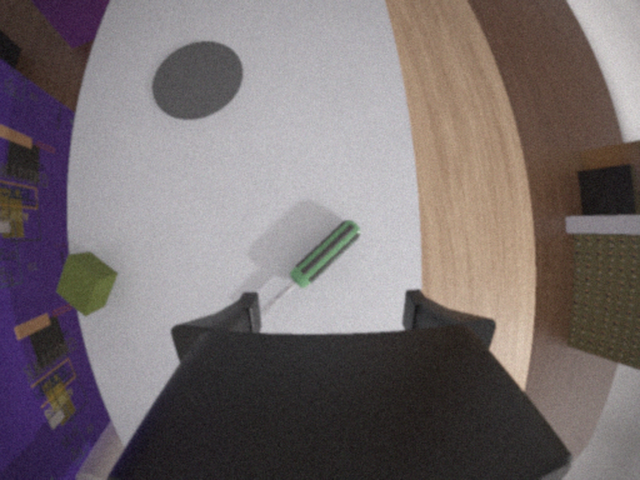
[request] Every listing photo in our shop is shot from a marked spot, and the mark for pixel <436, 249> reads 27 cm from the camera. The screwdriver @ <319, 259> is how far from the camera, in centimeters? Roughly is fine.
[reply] 22 cm
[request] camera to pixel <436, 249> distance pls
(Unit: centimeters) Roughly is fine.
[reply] 27 cm
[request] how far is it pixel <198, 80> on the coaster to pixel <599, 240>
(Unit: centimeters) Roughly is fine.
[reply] 199 cm
